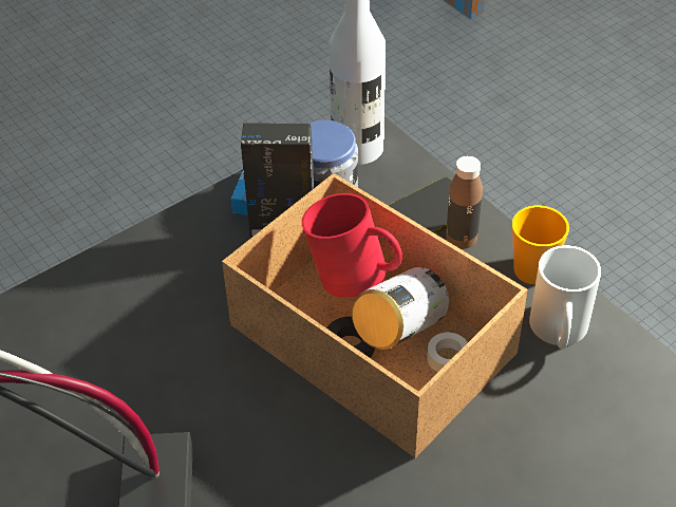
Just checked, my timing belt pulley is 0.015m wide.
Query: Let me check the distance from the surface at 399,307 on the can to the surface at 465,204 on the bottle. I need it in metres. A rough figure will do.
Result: 0.2m
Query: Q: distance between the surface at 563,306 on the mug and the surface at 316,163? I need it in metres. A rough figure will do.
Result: 0.4m
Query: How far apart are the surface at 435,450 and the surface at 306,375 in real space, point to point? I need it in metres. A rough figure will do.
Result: 0.2m
